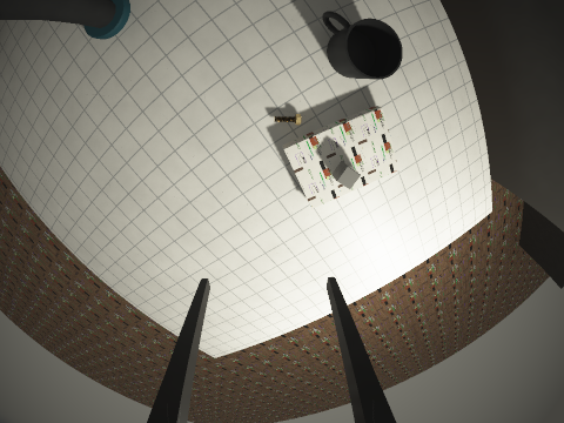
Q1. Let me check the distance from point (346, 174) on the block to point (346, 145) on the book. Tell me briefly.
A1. Approximately 52 mm.

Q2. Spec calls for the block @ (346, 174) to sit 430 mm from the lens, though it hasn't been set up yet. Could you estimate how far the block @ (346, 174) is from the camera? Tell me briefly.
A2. The depth is 392 mm.

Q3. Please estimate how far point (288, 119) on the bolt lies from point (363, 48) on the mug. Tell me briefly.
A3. Straight line: 179 mm.

